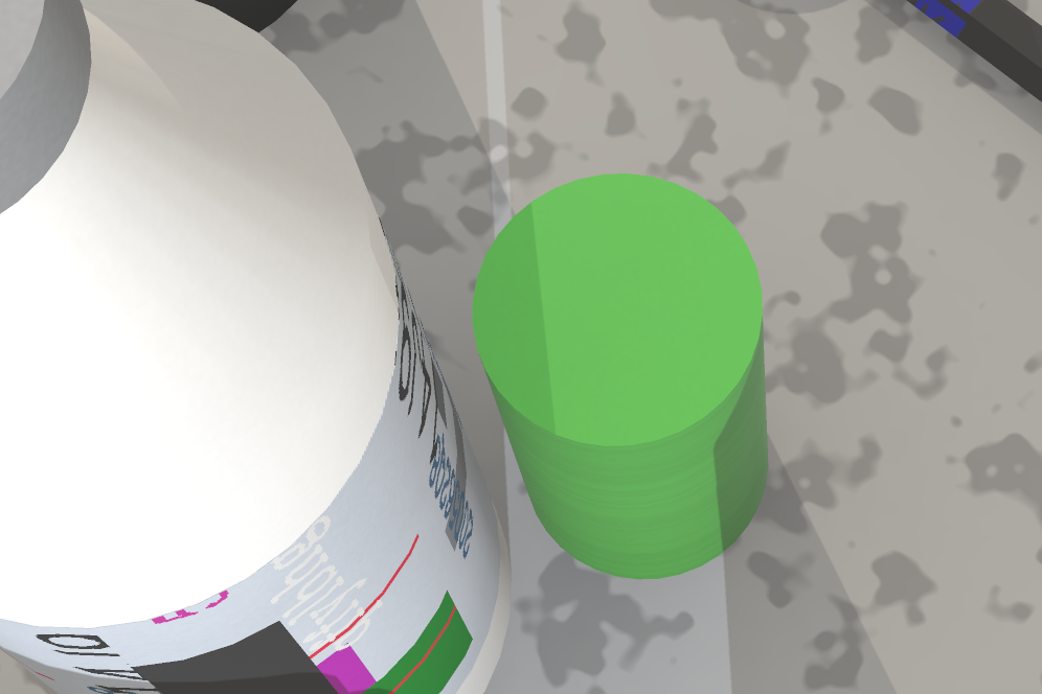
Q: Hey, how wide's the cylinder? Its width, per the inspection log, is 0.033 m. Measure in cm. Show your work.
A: Actual size ≈ 3.3 cm (as stated)
No estimate is needed, so the answer is 3.3 cm.
